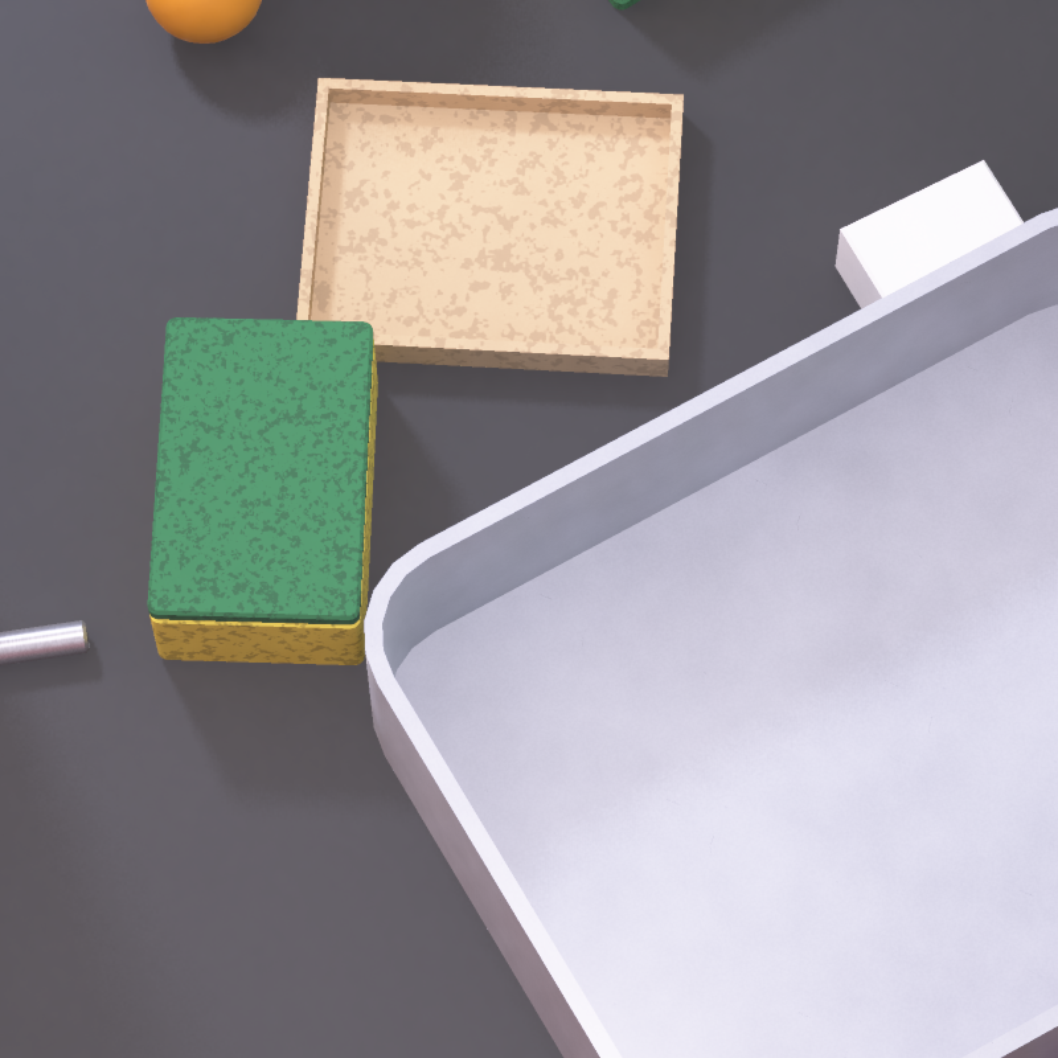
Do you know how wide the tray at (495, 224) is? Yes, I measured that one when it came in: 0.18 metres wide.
0.18 metres.
